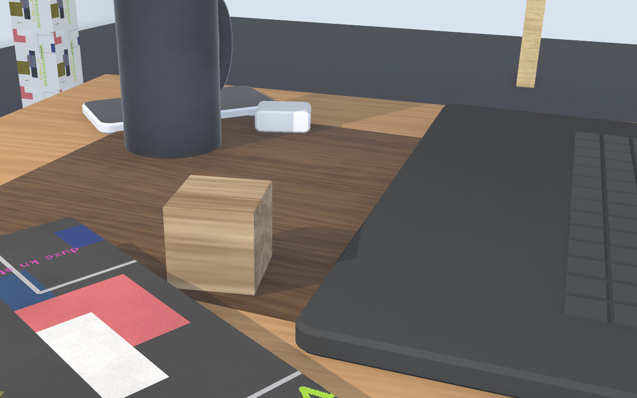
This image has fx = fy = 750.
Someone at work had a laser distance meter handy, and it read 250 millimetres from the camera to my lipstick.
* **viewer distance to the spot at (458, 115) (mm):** 564
